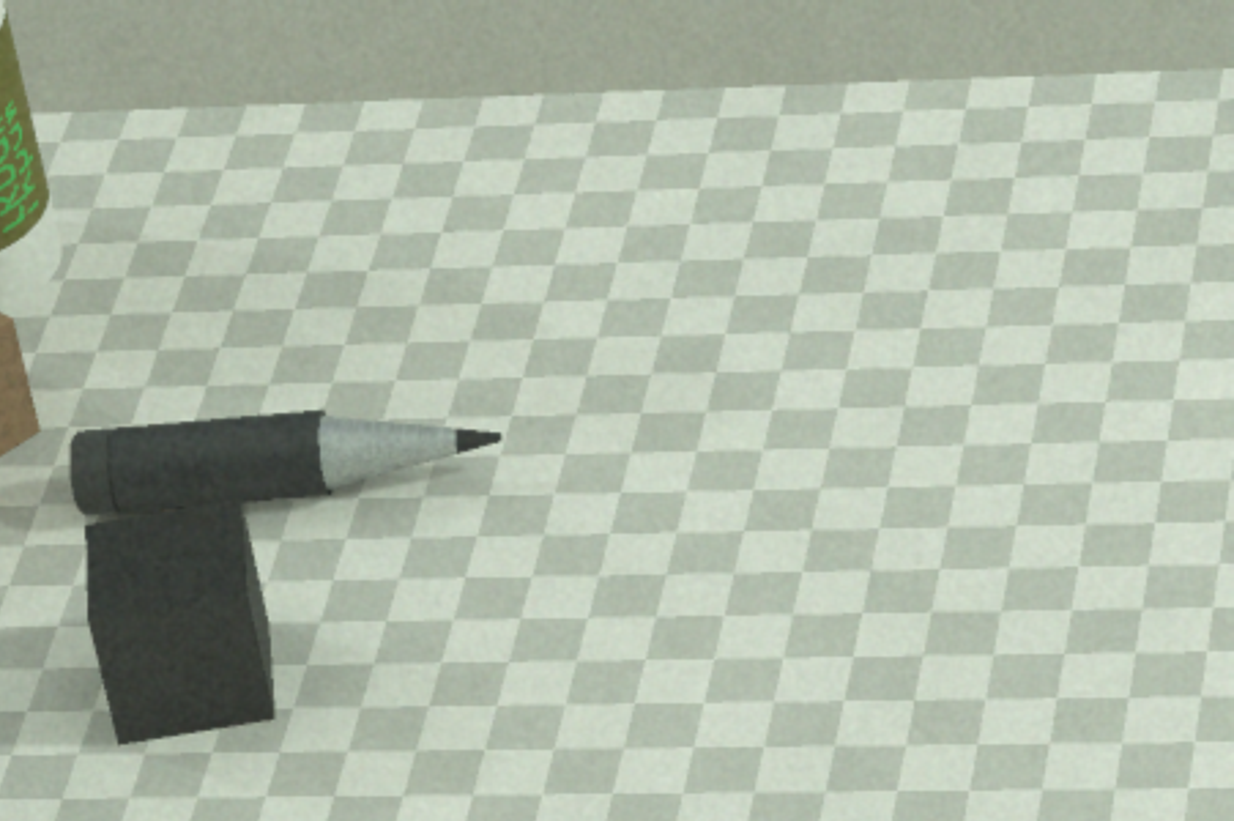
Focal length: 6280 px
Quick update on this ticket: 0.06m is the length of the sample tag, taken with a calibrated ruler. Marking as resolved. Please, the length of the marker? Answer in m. 0.09m
